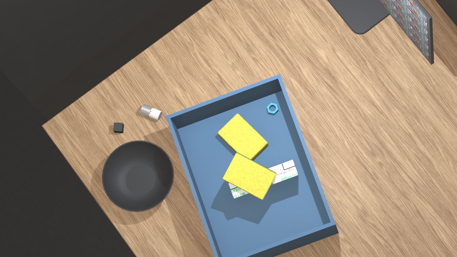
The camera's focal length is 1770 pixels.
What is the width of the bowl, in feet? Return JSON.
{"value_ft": 0.6}
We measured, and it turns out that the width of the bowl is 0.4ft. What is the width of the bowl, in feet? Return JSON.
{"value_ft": 0.4}
